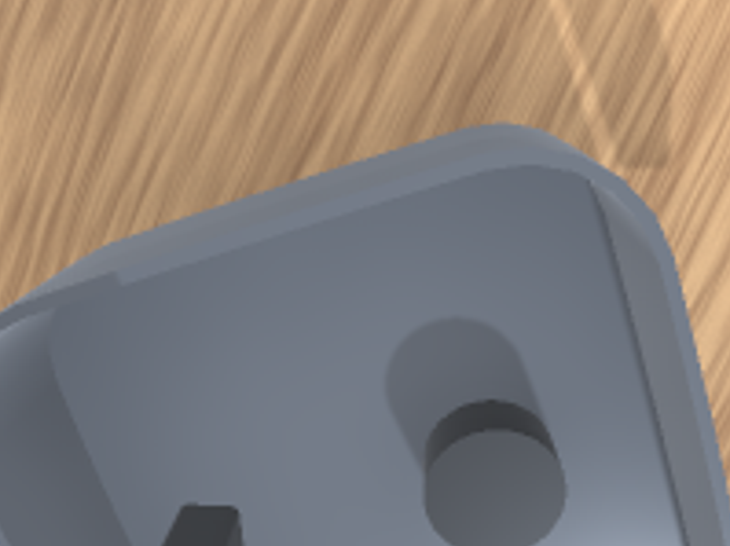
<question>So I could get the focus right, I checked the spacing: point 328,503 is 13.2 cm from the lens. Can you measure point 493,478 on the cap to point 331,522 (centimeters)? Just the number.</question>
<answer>2.7</answer>
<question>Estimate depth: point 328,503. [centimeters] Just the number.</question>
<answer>13.2</answer>
